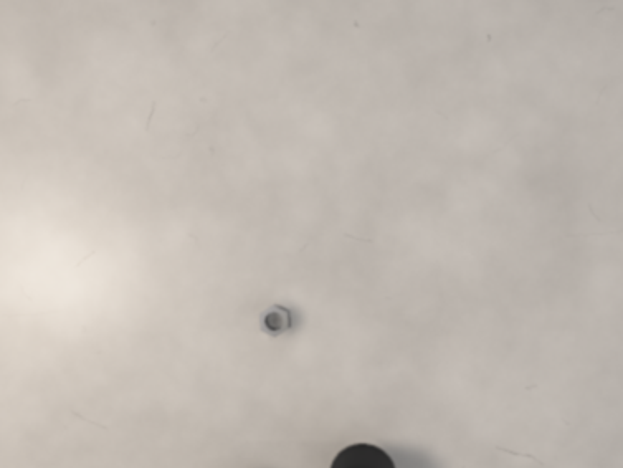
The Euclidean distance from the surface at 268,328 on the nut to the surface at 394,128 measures 132 millimeters.
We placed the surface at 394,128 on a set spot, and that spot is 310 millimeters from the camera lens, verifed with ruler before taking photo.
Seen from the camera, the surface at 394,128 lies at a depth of 310 millimeters.
